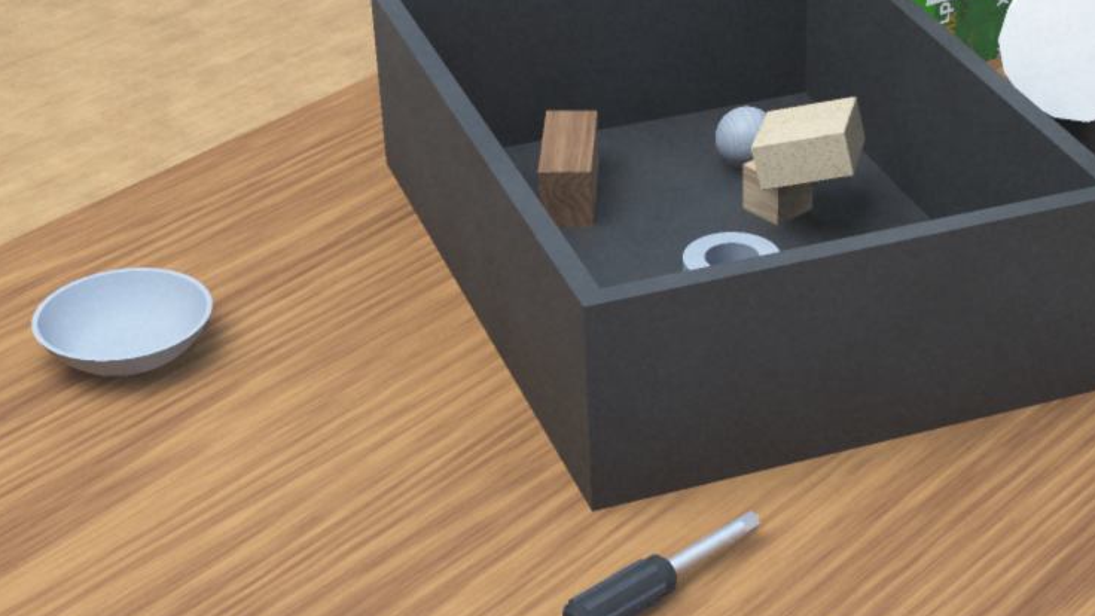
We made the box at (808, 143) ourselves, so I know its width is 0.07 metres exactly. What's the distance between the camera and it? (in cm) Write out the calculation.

True span ≈ 7.0 cm (as stated)
Edge pixels: (753, 153), (863, 134)
Apparent span = √((863 − 753)² + (153 − 134)²) = 112 px
Focal length ≈ 2220 px
Distance from the camera = focal length × true span ÷ apparent span = 2220 × 7.0 ÷ 112 = 138.8 cm
